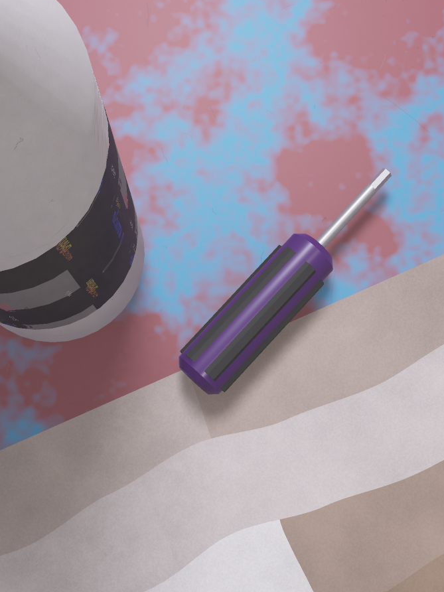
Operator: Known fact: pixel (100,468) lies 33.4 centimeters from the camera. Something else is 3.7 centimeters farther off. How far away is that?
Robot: That comes to 37.1 centimeters.
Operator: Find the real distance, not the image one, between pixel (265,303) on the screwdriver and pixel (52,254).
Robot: The distance from pixel (265,303) on the screwdriver to pixel (52,254) is 11 centimeters.
